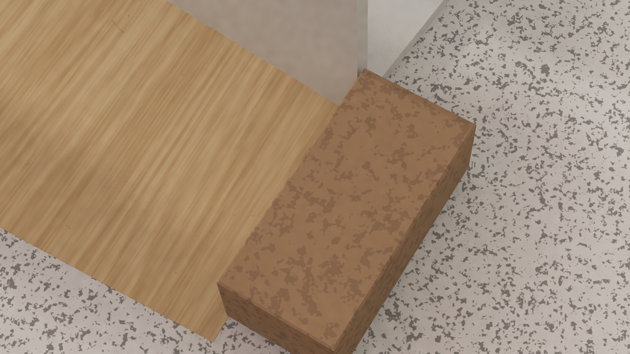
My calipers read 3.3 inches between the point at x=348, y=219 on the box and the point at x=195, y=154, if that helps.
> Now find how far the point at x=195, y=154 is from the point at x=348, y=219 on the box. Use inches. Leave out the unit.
3.3
